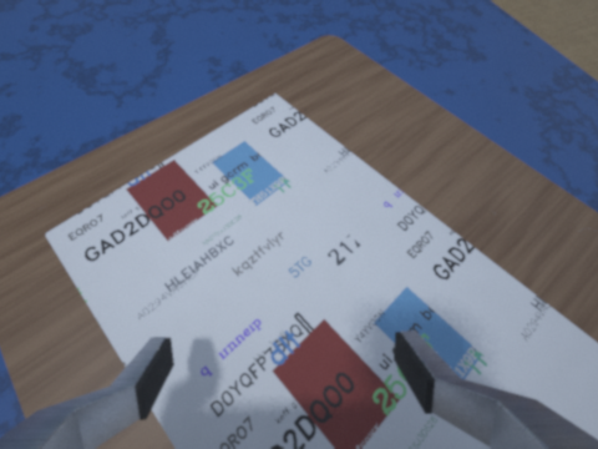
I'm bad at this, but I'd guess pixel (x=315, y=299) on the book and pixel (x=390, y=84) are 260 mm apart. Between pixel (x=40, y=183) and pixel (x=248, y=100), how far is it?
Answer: Somewhere around 172 mm.
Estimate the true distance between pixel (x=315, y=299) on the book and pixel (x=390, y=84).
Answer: approx 223 mm
